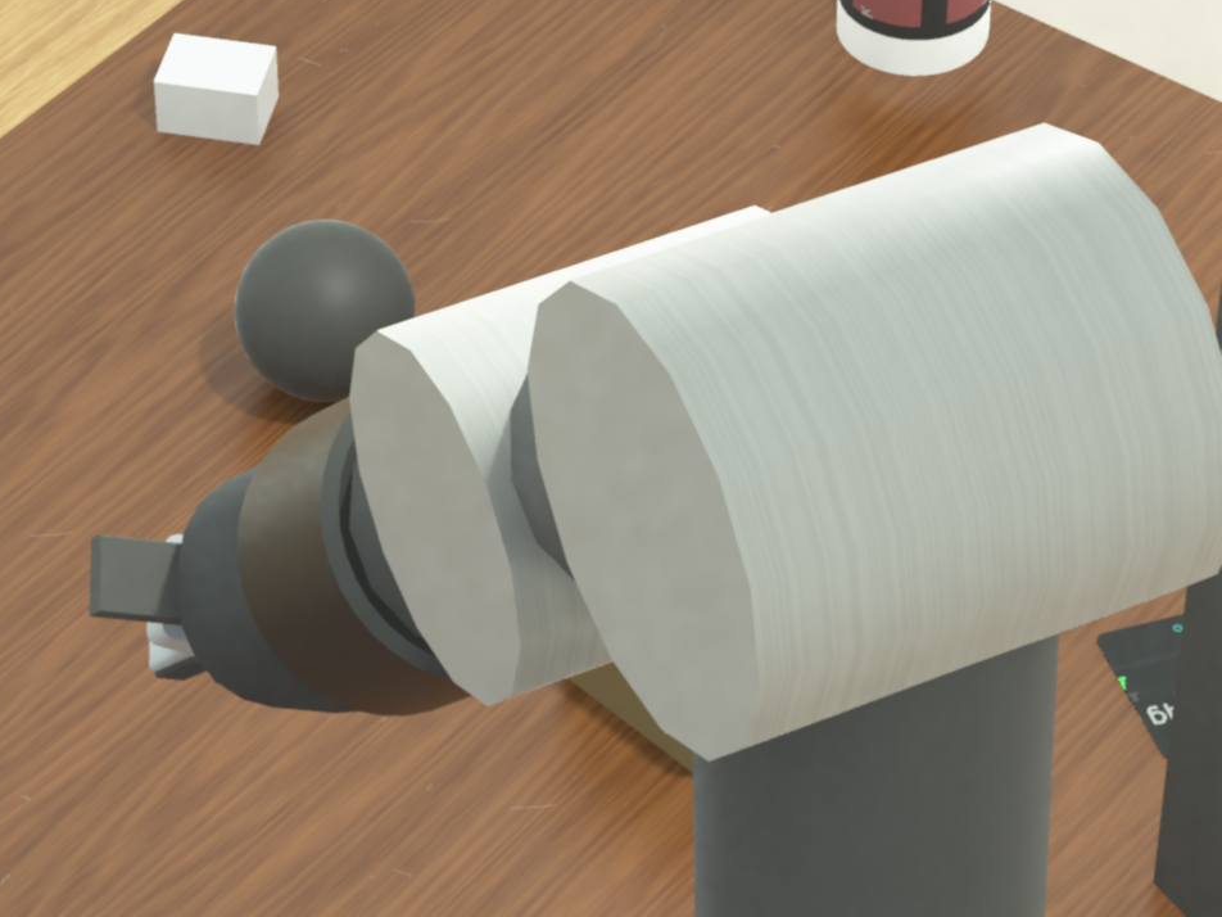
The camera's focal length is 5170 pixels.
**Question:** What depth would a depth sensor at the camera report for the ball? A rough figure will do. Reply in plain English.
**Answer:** The depth at the ball is 158 centimetres.

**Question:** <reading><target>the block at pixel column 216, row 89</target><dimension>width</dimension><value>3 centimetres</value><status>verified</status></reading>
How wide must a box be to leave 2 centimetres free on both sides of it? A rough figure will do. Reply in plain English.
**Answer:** Going by the figure you gave, it's 7 centimetres.

